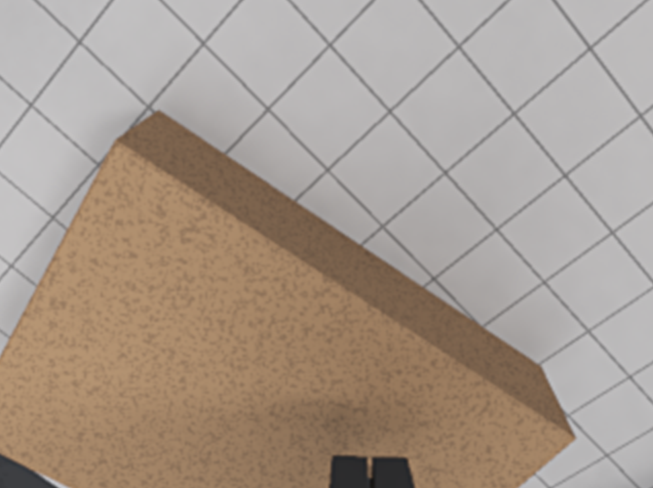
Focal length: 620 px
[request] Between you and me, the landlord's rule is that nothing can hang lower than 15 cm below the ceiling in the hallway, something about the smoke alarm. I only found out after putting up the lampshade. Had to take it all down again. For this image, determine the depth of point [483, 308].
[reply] Approx. 17.1 cm.
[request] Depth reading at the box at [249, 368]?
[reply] Approx. 14.2 cm.
